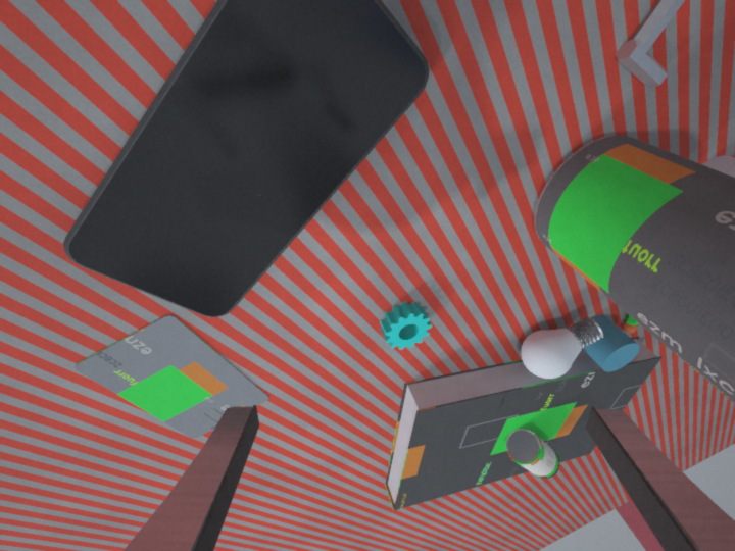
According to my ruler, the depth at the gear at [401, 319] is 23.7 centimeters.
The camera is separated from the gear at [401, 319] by 23.7 centimeters.
